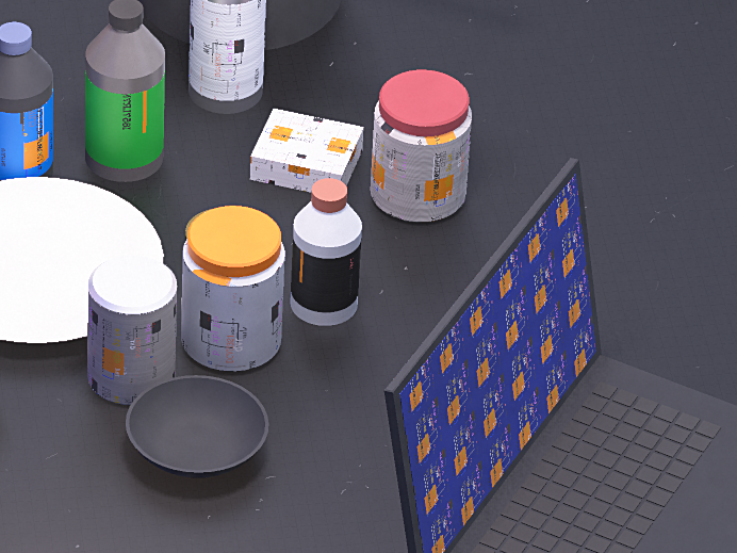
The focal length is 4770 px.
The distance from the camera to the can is 395 cm.
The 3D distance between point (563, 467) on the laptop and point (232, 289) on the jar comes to 31 cm.
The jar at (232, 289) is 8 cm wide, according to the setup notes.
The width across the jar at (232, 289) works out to 8 cm.
